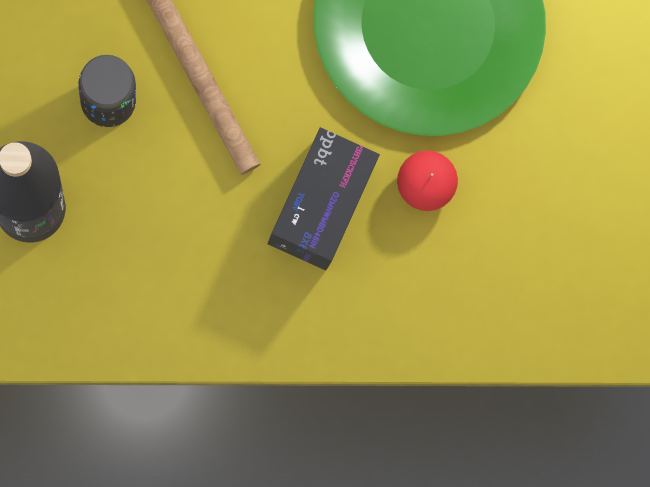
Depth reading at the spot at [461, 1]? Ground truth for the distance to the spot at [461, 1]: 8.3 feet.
It's 8.3 feet.
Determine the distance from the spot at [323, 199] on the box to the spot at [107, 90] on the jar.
0.8 feet
